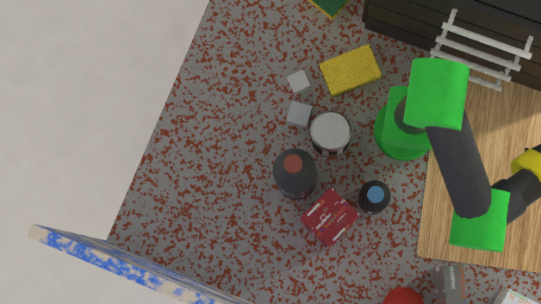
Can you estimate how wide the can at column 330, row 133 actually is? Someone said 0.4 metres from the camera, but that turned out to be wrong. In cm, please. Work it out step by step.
Depth ≈ 224.5 cm
Endpoints: (310, 133), (351, 133)
Apparent size = 351 − 310 = 41 px
Focal length ≈ 1260 px
Actual size = depth × apparent size ÷ focal length = 224.5 × 41 ÷ 1260 = 7.3 cm
